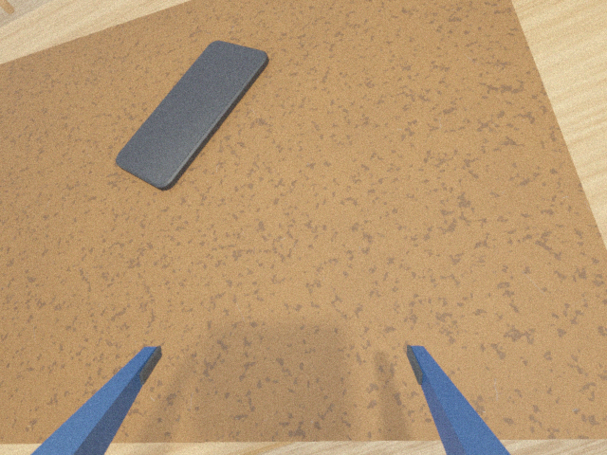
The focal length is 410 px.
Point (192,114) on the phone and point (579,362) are 31 centimetres apart.
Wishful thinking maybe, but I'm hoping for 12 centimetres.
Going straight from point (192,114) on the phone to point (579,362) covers 31 centimetres.
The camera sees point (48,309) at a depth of 30 centimetres.
